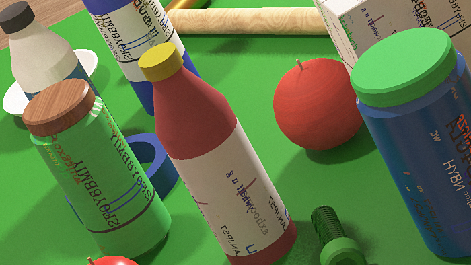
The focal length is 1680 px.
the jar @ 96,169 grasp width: 0.2 feet
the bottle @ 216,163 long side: 0.6 feet
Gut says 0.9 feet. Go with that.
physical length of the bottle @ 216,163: 0.6 feet
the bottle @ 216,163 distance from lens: 4 feet
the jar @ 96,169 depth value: 4.3 feet
